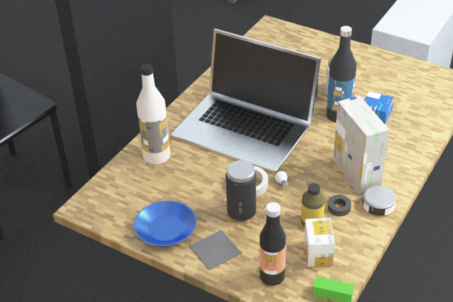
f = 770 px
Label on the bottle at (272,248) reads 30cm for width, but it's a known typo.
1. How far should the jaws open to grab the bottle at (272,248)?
6cm
